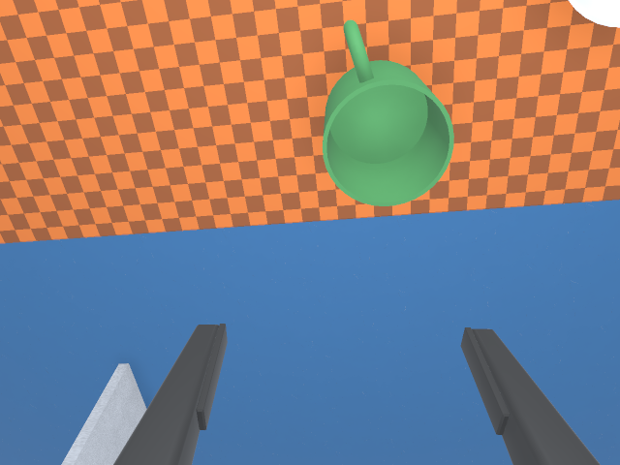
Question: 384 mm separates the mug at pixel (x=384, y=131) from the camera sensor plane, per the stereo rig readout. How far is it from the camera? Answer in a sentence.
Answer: The mug at pixel (x=384, y=131) has a depth from the camera of 384 mm.

